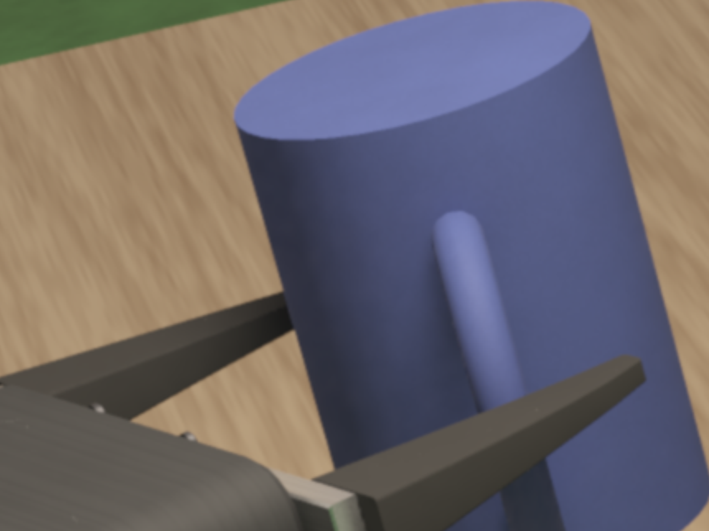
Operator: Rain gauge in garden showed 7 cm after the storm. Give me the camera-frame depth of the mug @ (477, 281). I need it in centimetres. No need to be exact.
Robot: 112 cm
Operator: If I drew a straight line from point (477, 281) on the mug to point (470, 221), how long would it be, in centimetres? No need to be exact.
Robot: 2 cm
